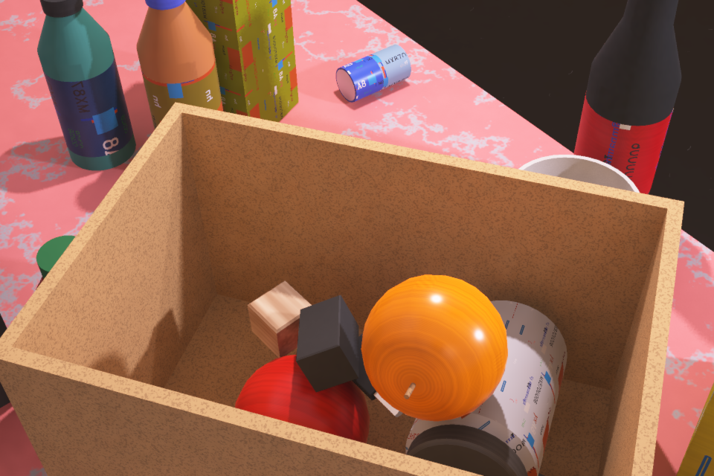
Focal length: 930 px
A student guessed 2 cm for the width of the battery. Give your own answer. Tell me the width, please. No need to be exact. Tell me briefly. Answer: Approximately 3 cm.
